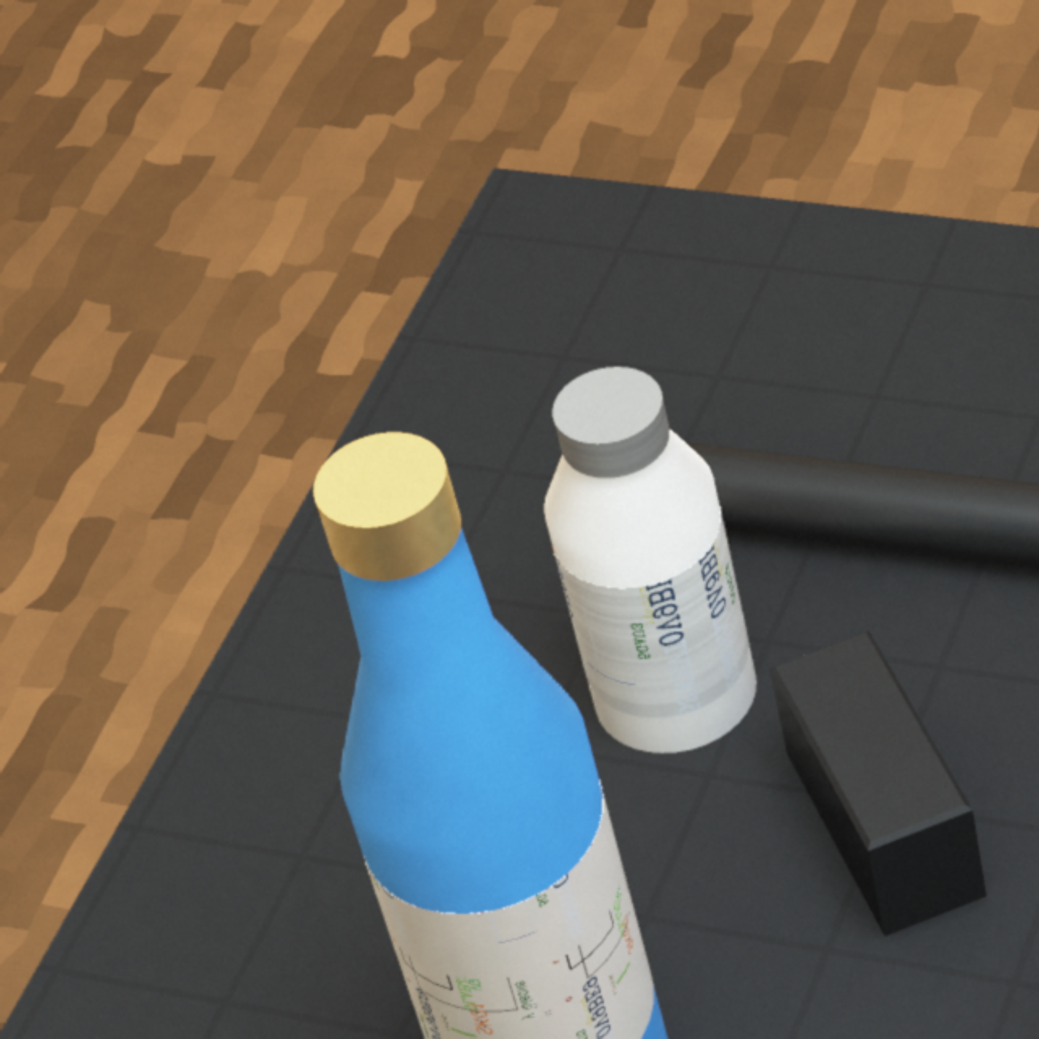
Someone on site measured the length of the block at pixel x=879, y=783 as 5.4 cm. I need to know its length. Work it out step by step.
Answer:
True size = 5.4 cm (your figure)
Answer: 5.4 cm
